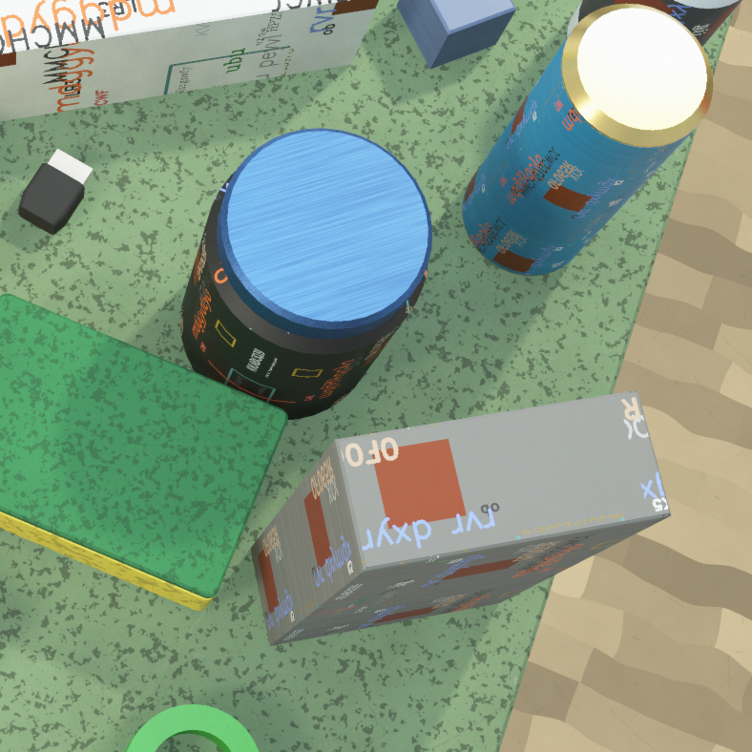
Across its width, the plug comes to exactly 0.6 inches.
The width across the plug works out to 0.6 inches.
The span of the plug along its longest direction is 0.9 inches.
